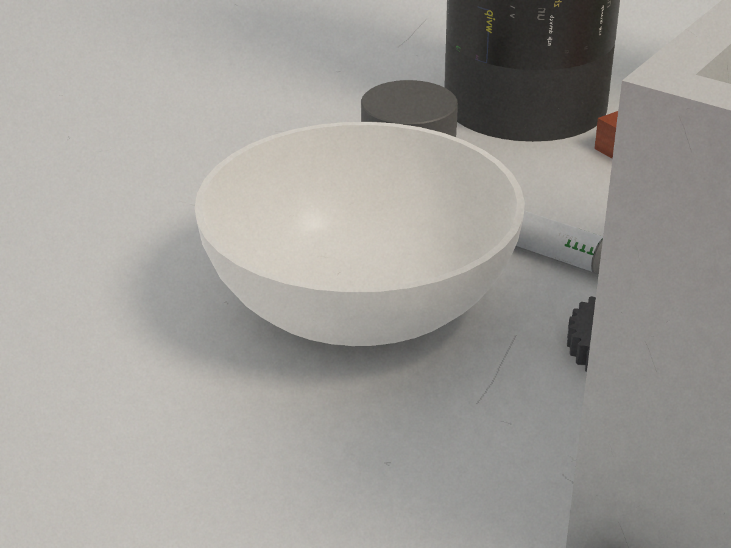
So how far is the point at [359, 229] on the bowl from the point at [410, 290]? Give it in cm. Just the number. 11.3
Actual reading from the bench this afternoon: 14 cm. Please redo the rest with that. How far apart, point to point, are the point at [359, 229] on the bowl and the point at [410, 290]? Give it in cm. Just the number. 14
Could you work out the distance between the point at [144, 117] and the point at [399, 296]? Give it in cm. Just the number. 33.4
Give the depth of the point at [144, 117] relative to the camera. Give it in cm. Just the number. 83.4
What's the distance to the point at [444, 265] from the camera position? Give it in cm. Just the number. 67.1
